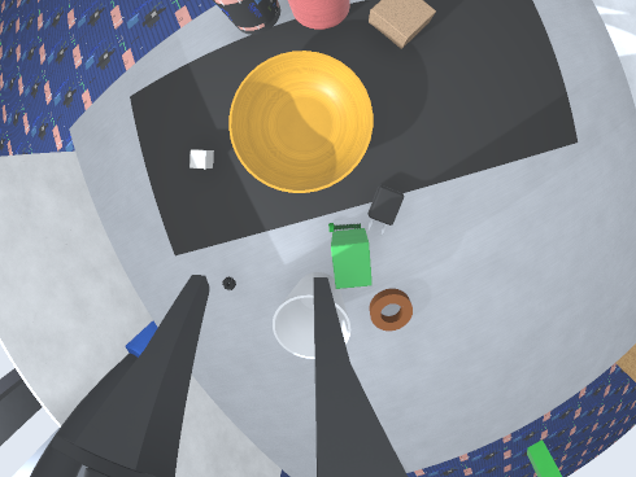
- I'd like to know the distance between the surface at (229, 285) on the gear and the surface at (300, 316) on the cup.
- About 4.7 in.
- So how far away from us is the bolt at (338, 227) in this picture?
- About 14.7 in.
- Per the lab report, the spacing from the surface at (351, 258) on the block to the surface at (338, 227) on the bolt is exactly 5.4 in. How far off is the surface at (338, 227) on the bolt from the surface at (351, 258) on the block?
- 5.4 in.
